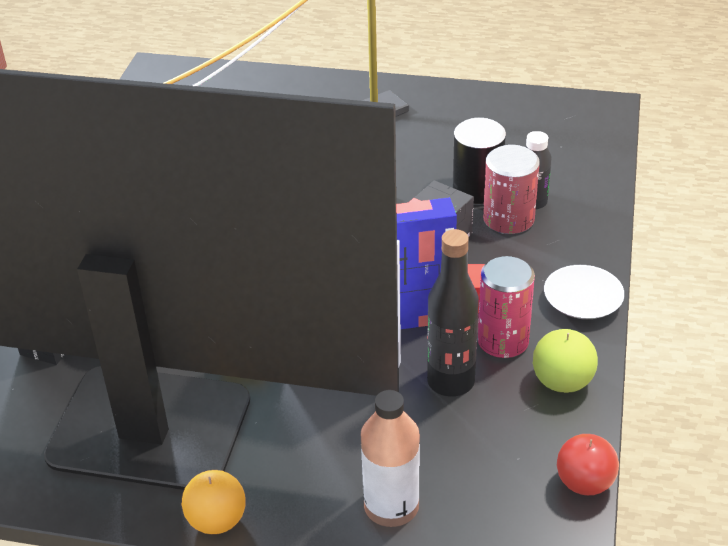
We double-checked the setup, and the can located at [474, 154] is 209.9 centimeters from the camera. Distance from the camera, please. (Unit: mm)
2099 mm
